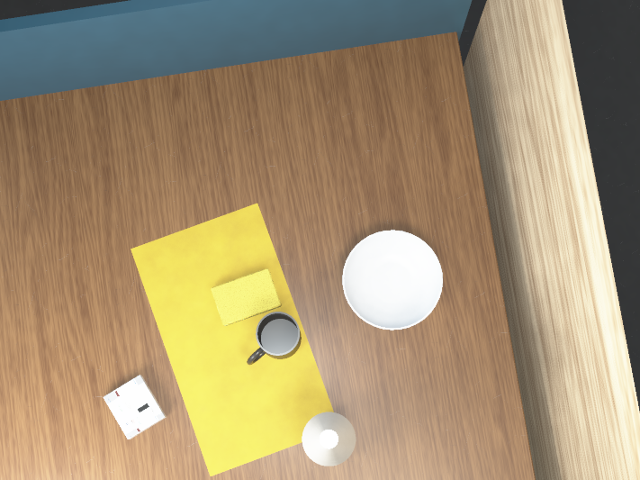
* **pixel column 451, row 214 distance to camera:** 8 feet
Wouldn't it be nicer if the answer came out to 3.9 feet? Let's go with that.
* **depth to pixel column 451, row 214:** 8 feet
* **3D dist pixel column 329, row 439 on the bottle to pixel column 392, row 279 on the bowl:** 1.4 feet
